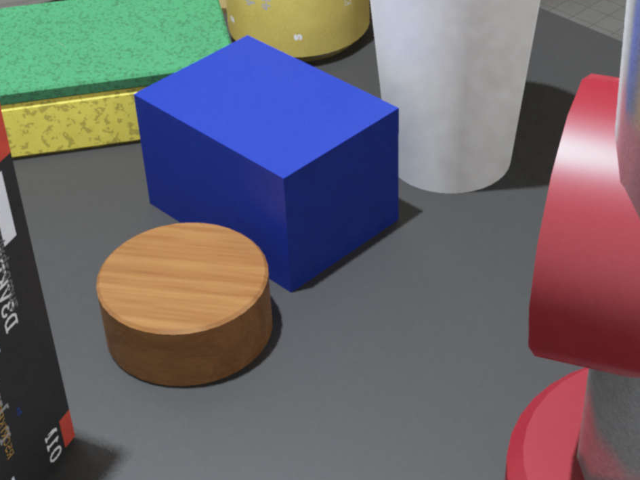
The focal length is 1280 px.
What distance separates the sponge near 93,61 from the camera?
roughly 50.3 cm
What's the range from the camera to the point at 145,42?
roughly 51.3 cm
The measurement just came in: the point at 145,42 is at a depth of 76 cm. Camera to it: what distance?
76 cm
